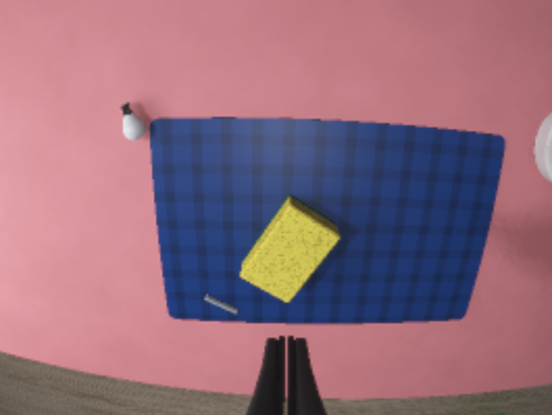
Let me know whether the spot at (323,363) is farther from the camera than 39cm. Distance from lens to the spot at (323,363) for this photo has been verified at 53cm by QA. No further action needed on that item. yes
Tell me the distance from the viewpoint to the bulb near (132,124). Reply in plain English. The camera is 39cm from the bulb near (132,124).
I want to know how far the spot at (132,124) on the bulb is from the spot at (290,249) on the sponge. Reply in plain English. I get 22cm.
